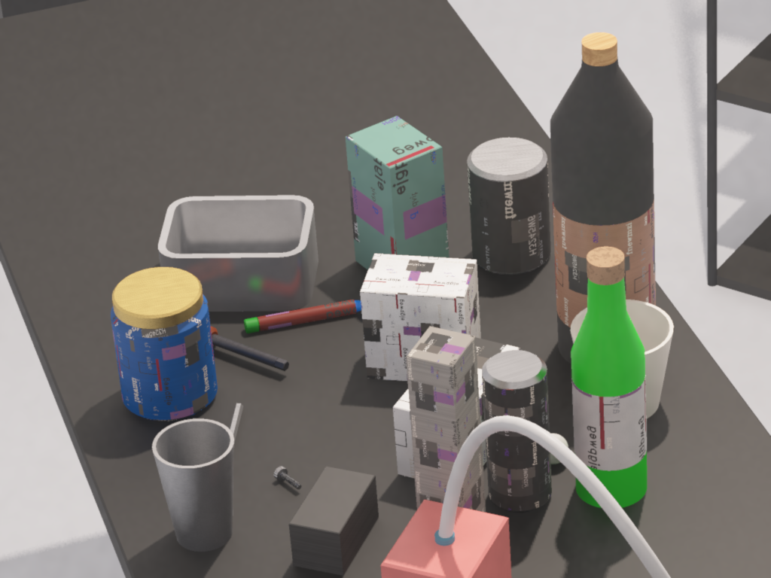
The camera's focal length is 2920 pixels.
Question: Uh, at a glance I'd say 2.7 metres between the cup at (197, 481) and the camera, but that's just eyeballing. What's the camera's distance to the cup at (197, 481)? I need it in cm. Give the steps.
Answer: Real size: about 10.8 cm
Endpoints: (193, 419), (193, 550)
Apparent size = 550 - 419 = 131 px
Distance from the camera = focal length * real size / apparent size = 2920 * 10.8 / 131 = 240.7 cm
